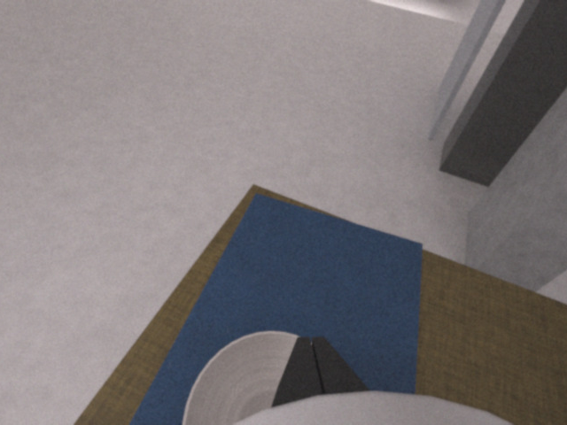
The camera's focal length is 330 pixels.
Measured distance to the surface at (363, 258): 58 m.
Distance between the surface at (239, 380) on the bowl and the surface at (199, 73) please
Around 244 cm
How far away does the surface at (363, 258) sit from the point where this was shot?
58 m can't be right. It looks like about 58 cm.
